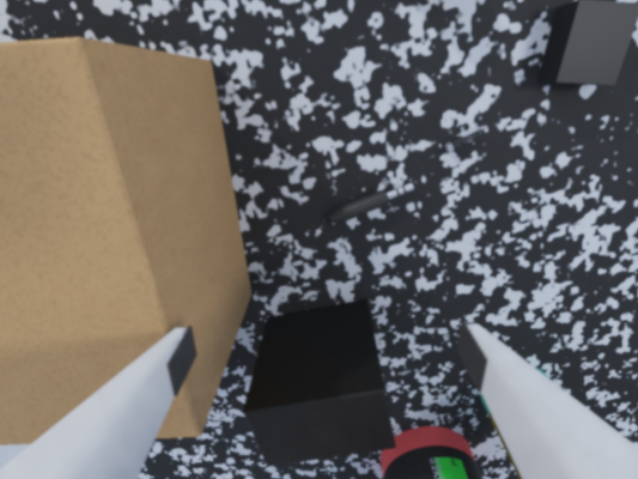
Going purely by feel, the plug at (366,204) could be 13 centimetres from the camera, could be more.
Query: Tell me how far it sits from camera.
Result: Its depth is about 17.9 centimetres.
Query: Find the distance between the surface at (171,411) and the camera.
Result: The depth is 11.9 centimetres.
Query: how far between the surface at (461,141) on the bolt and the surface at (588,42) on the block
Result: That's roughly 5.8 centimetres.
